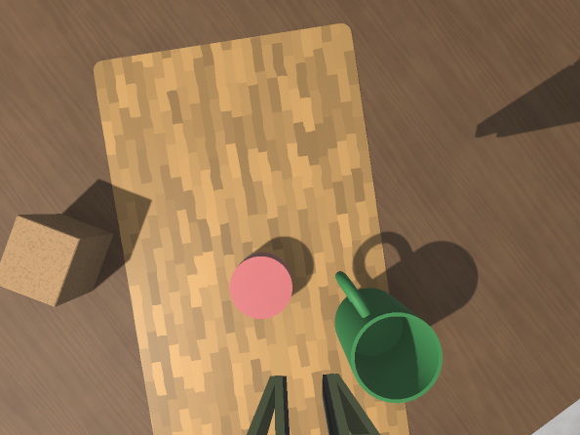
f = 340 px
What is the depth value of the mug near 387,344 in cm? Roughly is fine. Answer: 36 centimetres
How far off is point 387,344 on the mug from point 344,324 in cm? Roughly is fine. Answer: 7 centimetres
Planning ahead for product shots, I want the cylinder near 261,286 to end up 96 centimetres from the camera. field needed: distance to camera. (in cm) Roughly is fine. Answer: 33 centimetres
